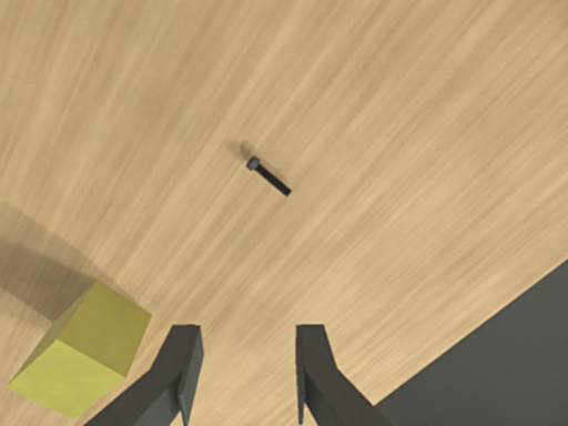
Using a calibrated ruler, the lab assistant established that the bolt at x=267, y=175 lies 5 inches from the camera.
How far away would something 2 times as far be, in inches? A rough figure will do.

Going by the figure you gave, it's 10 inches.

